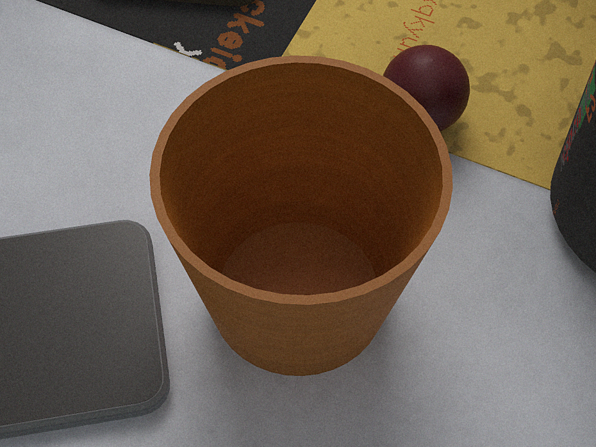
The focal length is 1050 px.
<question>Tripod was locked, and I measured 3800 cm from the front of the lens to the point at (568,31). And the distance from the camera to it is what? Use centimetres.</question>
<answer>I think there's been a mix-up: it looks like 45 cm, not 3800 cm.</answer>
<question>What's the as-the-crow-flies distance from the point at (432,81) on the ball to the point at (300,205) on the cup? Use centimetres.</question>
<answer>7 cm</answer>
